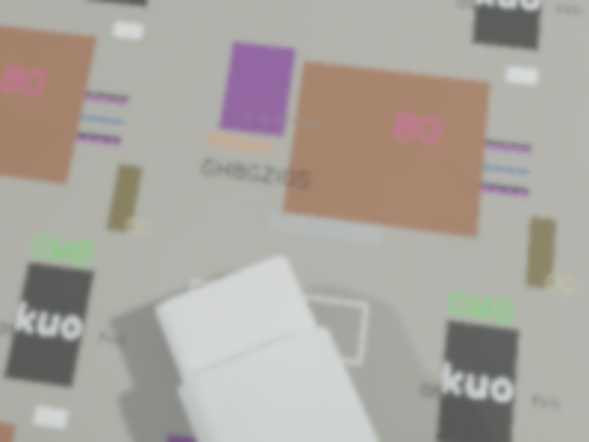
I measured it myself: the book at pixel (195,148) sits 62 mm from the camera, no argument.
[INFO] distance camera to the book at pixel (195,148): 62 mm
